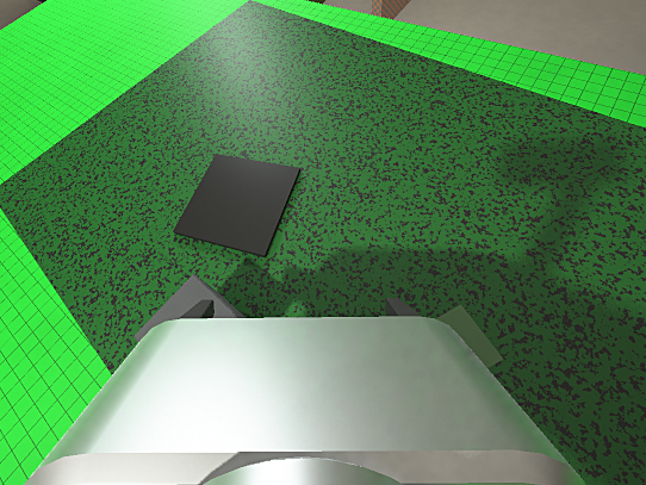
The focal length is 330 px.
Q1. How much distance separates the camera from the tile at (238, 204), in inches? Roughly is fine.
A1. 10 inches

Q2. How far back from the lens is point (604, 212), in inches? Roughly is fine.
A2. 9 inches

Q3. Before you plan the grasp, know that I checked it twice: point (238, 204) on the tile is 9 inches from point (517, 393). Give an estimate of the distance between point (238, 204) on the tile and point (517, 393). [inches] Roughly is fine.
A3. 9 inches

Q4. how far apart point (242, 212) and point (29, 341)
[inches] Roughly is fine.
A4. 8 inches

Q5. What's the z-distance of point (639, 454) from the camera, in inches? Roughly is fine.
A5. 8 inches

